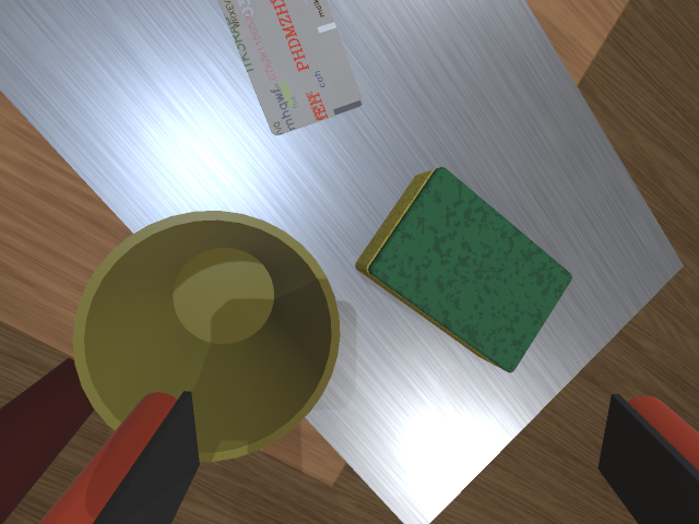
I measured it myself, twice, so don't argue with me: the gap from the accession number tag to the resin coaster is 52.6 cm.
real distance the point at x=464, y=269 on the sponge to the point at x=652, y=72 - 138.3 cm
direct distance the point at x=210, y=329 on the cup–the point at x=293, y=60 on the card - 14.8 cm
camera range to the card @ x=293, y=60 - 23 cm
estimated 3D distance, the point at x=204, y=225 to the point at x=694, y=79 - 161.8 cm
